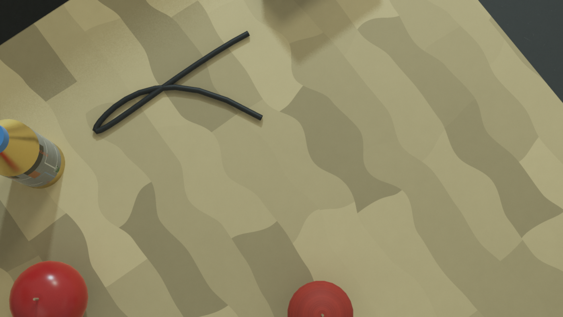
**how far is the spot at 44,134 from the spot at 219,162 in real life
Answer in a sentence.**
A string stretched from the spot at 219,162 to the spot at 44,134 would measure 8.1 inches.

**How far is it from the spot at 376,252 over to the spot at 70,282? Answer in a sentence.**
The vector from the spot at 376,252 to the spot at 70,282 has a length of 13.1 inches.

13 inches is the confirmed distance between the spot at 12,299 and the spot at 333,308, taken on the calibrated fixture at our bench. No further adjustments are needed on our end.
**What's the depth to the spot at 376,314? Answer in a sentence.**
Seen from the camera, the spot at 376,314 lies at a depth of 30.4 inches.

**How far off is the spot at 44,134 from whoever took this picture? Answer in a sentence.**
The spot at 44,134 has a depth from the camera of 31.8 inches.

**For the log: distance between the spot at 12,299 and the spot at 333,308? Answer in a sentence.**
The distance from the spot at 12,299 to the spot at 333,308 is 13 inches.

